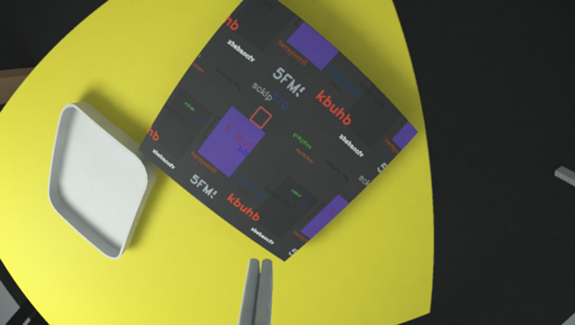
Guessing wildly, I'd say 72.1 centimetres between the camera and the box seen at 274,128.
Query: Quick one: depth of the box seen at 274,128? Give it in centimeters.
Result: about 20.7 centimetres
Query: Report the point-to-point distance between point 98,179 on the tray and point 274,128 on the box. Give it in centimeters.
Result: about 23.3 centimetres
